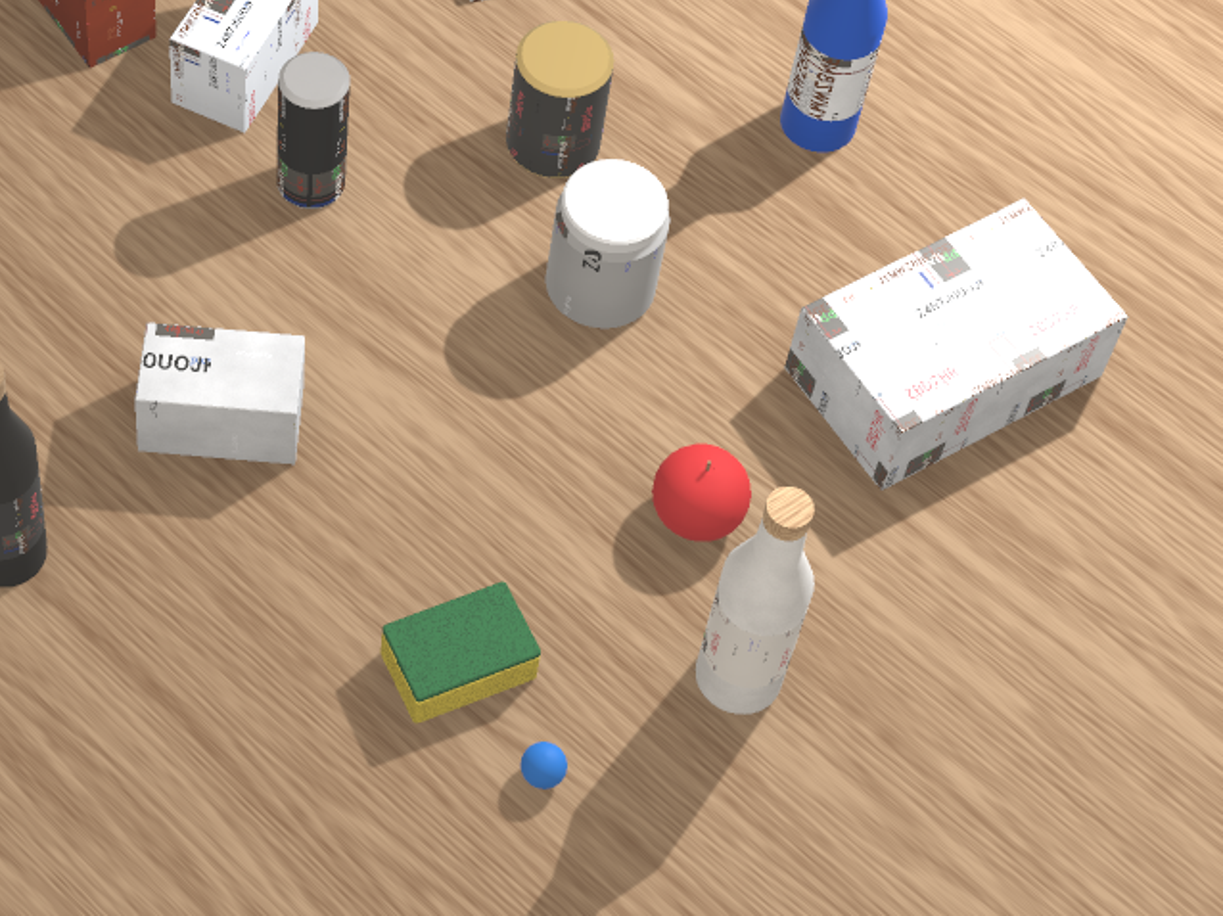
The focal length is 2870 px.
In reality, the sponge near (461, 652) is 0.07 metres wide.
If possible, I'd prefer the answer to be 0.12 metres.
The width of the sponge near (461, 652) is 0.07 metres.
